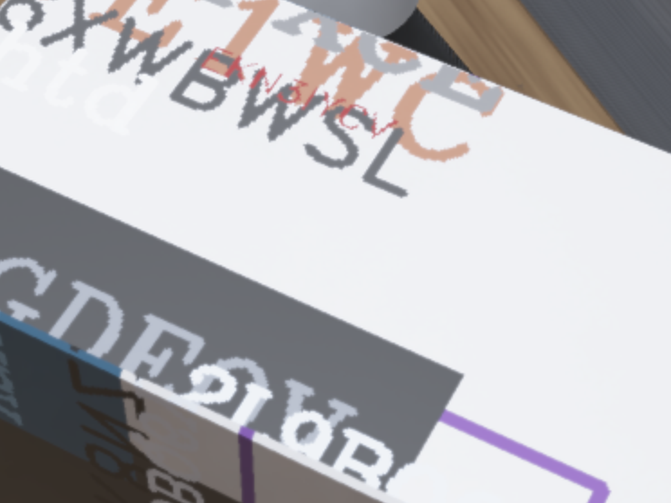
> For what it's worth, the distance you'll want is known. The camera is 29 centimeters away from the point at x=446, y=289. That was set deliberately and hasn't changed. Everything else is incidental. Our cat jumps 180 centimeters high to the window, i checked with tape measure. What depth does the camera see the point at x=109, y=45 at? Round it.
Around 32 centimeters
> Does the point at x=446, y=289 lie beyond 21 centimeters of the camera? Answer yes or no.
Yes
